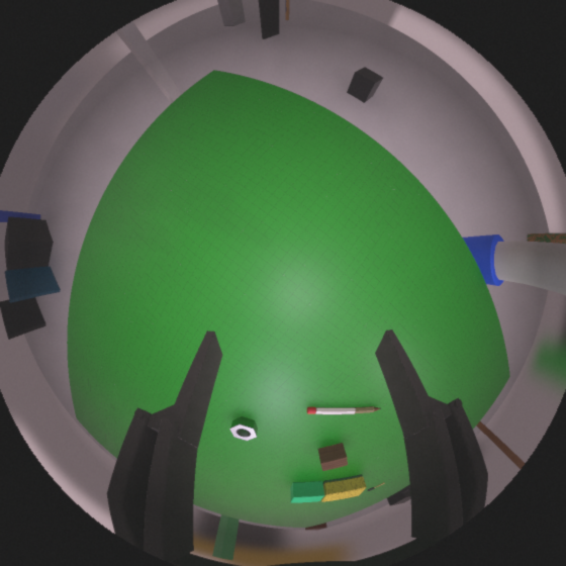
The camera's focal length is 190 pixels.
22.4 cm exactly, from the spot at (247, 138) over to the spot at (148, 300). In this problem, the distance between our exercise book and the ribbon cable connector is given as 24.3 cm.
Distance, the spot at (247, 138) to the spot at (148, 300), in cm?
22.4 centimetres.
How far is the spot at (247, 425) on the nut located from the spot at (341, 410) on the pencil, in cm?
12.4 centimetres.
